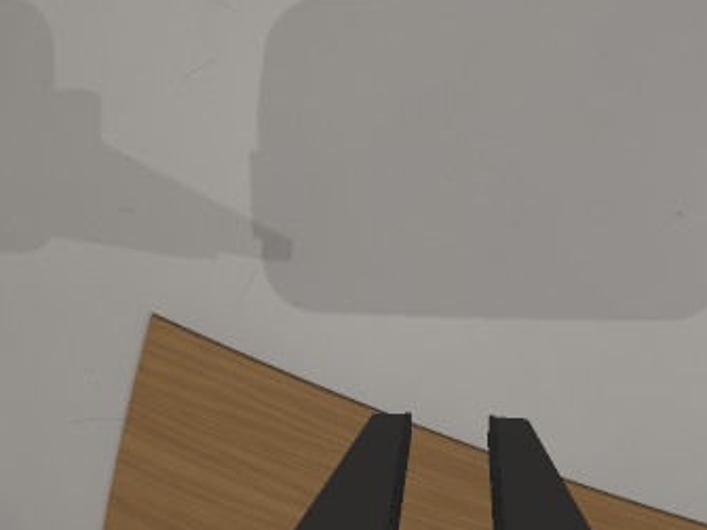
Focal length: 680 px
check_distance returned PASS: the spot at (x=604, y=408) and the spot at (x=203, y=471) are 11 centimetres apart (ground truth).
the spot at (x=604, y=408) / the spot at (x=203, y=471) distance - 11 centimetres
